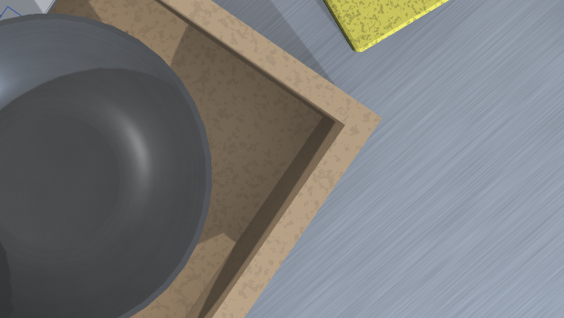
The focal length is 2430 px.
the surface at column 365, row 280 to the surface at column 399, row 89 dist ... 0.4 ft
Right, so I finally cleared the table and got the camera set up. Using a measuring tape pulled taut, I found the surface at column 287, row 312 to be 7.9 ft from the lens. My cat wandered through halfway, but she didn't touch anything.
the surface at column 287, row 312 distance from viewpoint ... 7.9 ft
